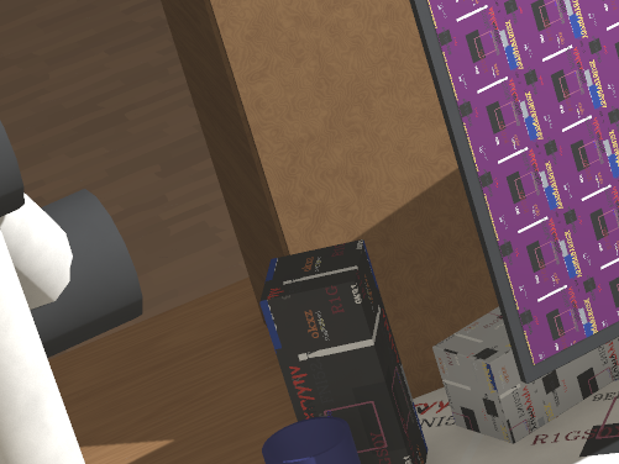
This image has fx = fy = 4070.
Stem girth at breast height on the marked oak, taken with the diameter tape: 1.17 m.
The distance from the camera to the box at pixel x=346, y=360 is 2.95 m.
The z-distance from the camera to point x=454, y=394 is 3.06 m.
